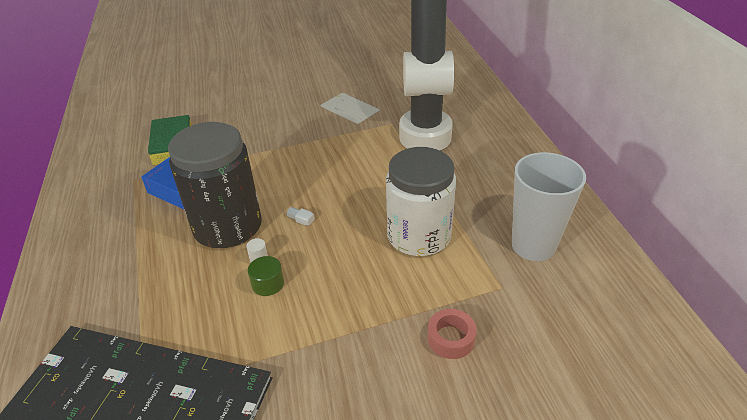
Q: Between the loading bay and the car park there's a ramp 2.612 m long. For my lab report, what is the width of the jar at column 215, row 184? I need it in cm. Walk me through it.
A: Depth ~ 65.0 cm
Endpoints: (180, 196), (251, 173)
Span in pixels = sqrt((251 - 180)**2 + (196 - 173)**2) = 75 px
Focal length ~ 570 px
Actual span = depth * span in pixels / focal length = 65.0 * 75 / 570 = 8.6 cm
